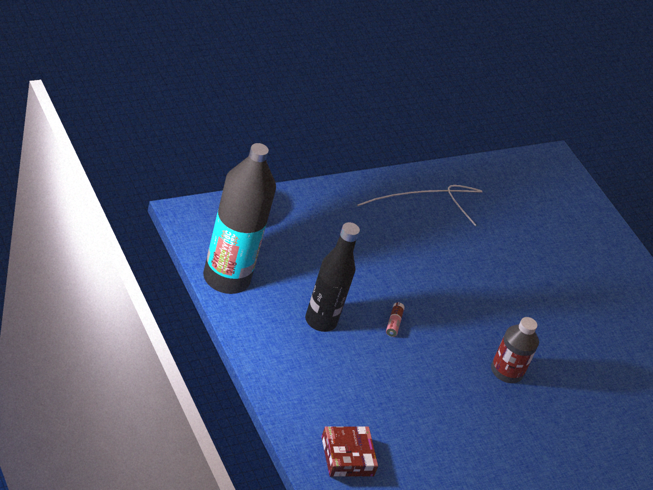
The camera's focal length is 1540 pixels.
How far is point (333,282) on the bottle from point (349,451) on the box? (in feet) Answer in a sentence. That's roughly 1 ft.
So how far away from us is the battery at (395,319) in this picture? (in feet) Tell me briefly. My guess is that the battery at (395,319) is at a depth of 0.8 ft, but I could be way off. Roughly 9.1 ft.
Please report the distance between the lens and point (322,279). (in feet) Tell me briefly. Around 8.8 ft.
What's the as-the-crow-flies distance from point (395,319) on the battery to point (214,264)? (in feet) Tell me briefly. ~1.1 ft
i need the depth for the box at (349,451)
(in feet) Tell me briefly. Close to 8.3 ft.
